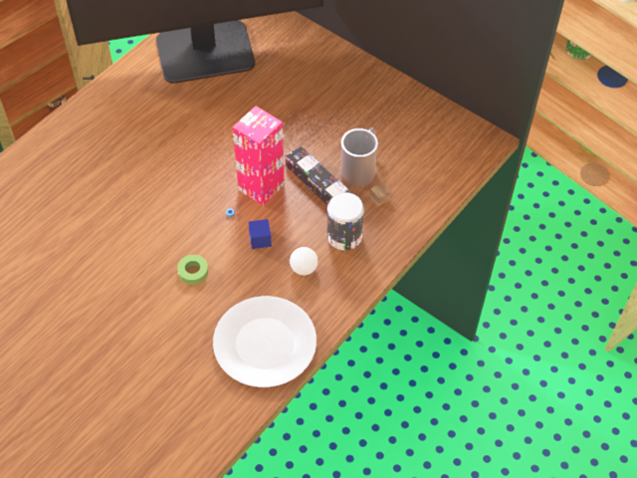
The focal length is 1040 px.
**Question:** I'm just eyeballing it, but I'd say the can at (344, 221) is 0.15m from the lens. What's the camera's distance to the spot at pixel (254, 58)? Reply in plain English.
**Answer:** About 2.49m from the camera.

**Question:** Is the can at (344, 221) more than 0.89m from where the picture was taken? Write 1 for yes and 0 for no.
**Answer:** 1

